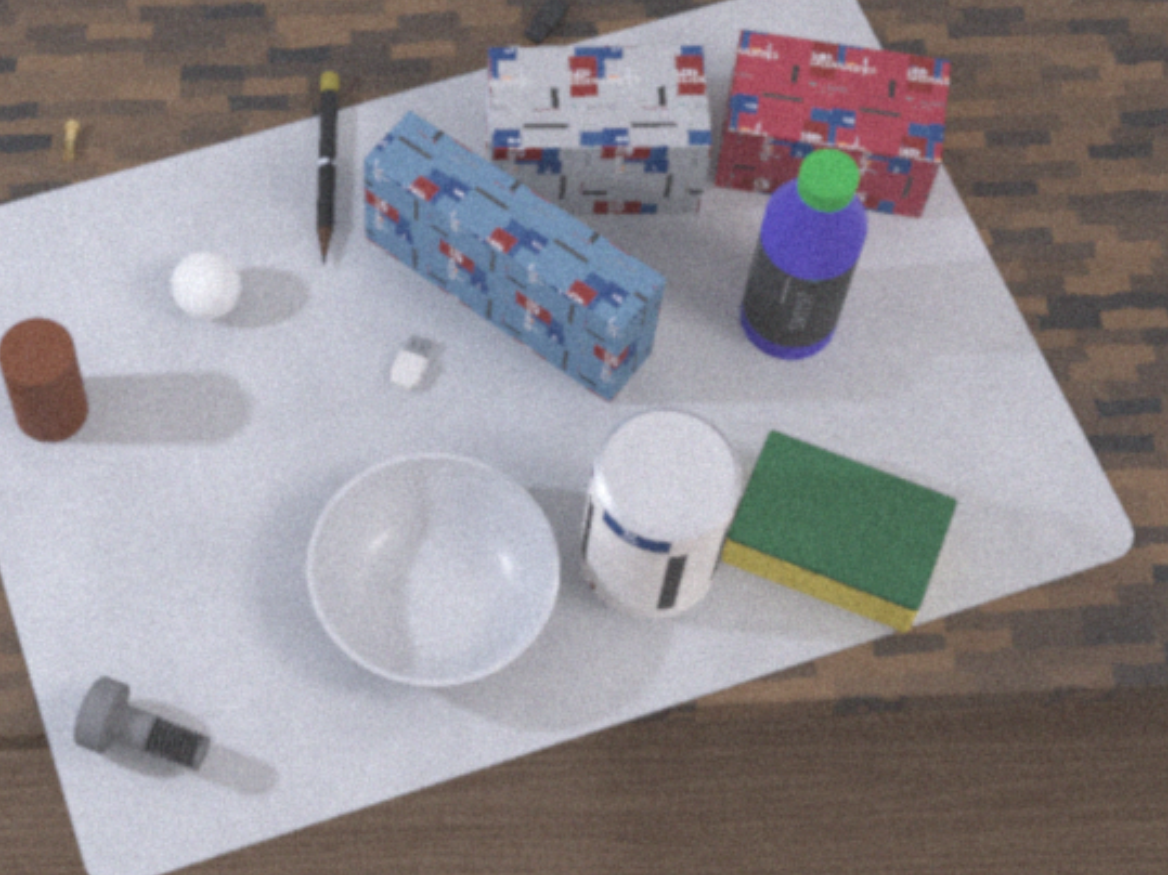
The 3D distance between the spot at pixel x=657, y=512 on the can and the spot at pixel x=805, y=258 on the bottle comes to 0.17 m.
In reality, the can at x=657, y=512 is 0.07 m wide.
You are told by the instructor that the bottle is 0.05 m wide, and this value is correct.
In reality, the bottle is 0.05 m wide.
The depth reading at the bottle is 1.24 m.
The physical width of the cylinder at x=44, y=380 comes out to 0.04 m.
